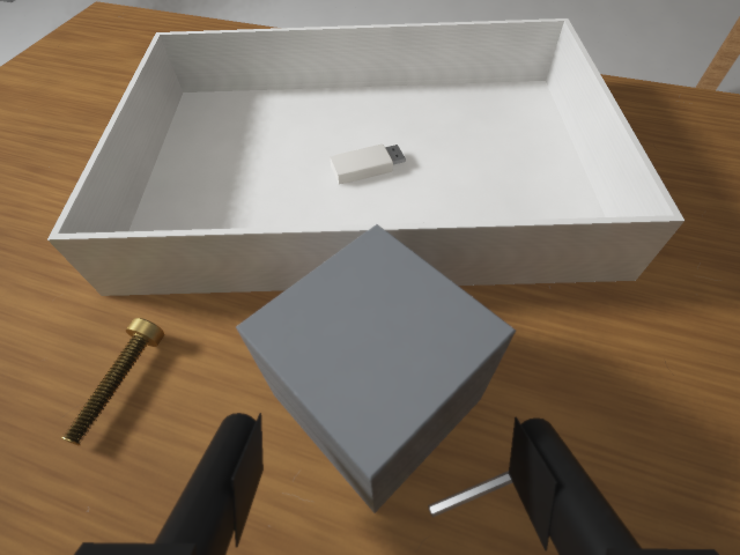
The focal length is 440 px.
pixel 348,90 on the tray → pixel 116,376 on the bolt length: 9.4 inches
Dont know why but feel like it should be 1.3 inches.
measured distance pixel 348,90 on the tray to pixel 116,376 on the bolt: 9.4 inches
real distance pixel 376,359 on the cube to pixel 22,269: 8.5 inches
